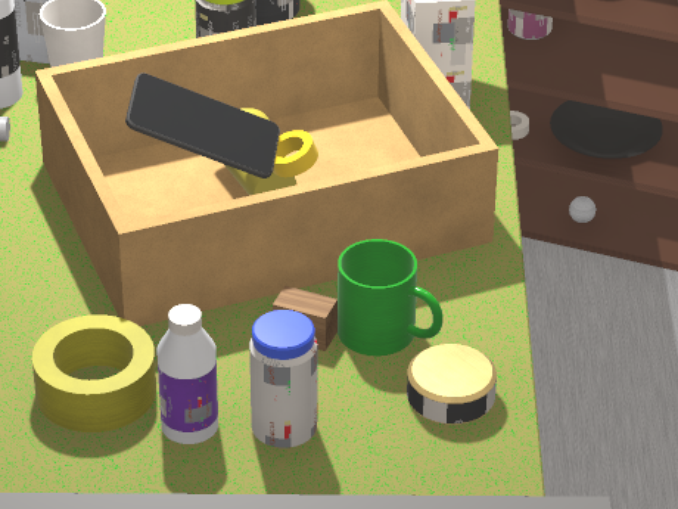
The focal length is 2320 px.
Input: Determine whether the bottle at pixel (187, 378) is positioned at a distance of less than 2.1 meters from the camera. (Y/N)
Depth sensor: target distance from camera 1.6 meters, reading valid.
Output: Y
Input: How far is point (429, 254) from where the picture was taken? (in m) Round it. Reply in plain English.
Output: The camera sees point (429, 254) at a depth of 1.8 meters.
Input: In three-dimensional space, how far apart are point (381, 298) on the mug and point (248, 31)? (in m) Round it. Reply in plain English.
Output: The segment joining point (381, 298) on the mug and point (248, 31) has a length of 0.3 meters.
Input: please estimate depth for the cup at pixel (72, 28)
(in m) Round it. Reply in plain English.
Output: Relative to the camera, the cup at pixel (72, 28) sits at a depth of 1.9 meters.
